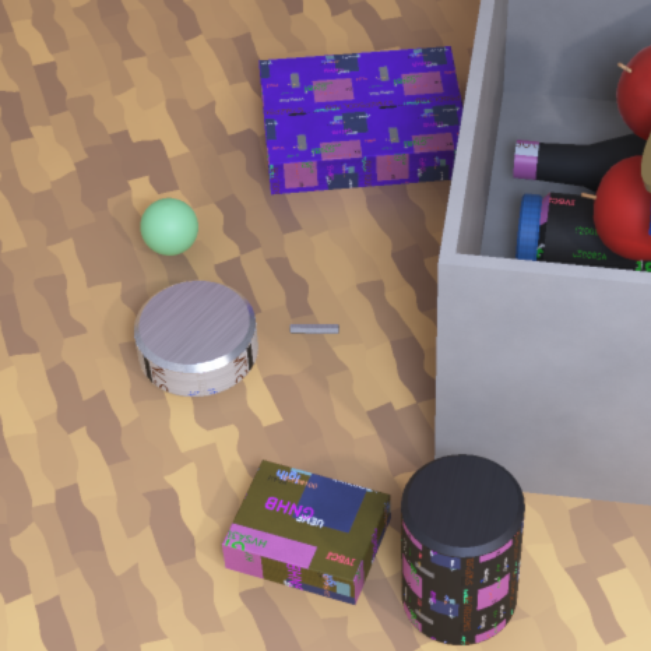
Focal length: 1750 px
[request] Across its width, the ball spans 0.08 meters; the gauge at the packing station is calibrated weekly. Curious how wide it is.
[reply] 0.08 meters, going by the figure you gave.
